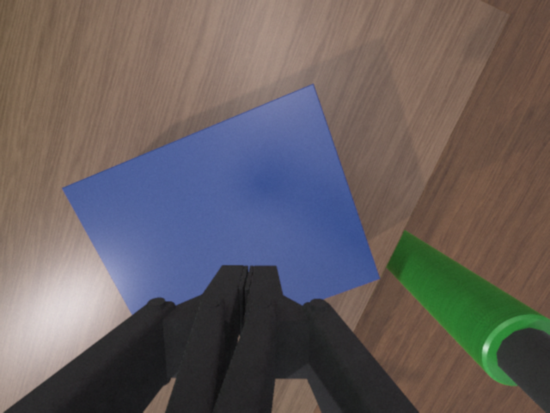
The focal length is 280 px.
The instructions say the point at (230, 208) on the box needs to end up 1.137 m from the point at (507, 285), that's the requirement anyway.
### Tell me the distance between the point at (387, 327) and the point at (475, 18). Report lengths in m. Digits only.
1.048

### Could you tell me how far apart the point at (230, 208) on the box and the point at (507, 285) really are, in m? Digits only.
1.237

